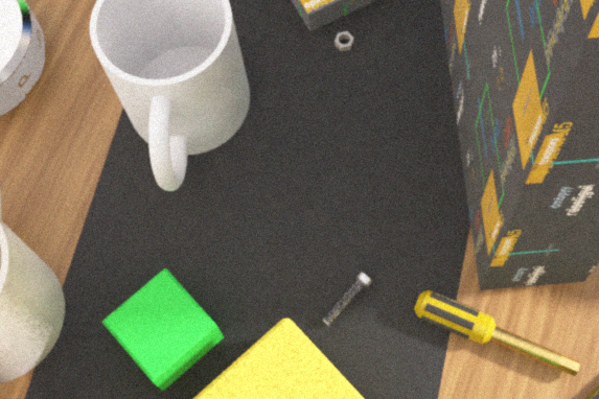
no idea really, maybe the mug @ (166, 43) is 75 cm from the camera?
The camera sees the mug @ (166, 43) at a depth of 56 cm.
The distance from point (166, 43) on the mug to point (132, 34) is 3 cm.
